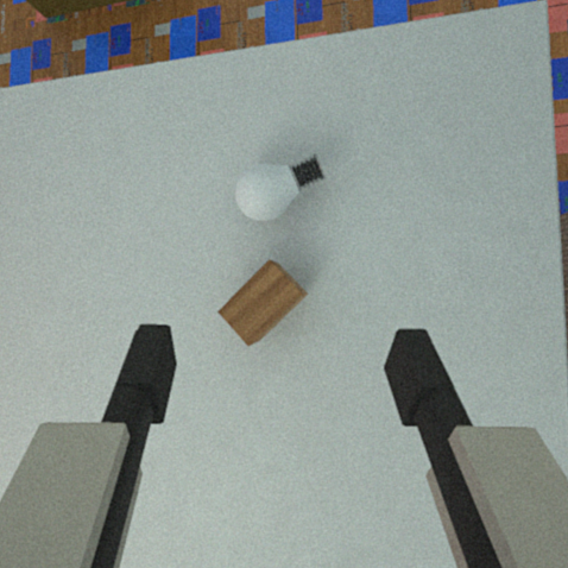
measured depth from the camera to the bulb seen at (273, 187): 20.4 cm
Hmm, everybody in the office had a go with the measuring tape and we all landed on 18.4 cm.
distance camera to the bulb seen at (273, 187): 18.4 cm
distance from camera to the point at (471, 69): 19.5 cm
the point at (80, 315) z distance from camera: 23.3 cm
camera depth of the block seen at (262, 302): 18.6 cm
